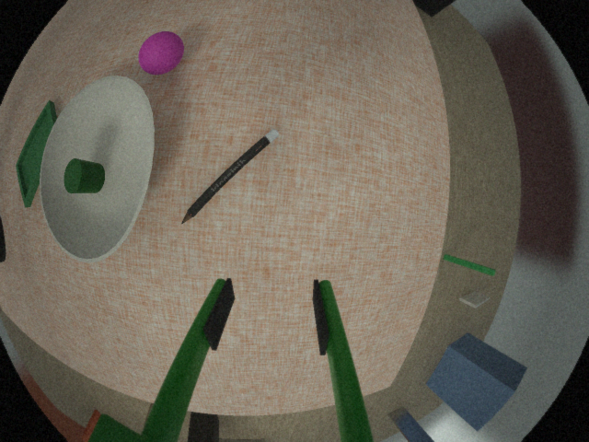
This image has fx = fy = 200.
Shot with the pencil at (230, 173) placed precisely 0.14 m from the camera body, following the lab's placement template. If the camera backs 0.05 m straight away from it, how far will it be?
0.19 m
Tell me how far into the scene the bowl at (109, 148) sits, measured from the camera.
About 0.112 m
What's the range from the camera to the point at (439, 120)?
About 0.193 m
